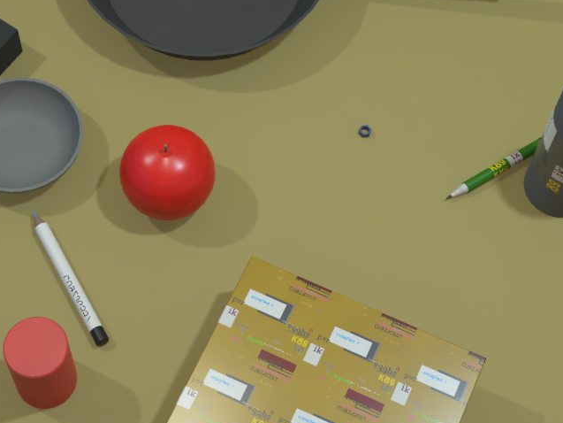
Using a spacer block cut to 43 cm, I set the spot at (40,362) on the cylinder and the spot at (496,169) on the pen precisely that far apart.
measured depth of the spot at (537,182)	114 cm
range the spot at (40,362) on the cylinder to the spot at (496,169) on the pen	43 cm
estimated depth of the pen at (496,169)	117.2 cm
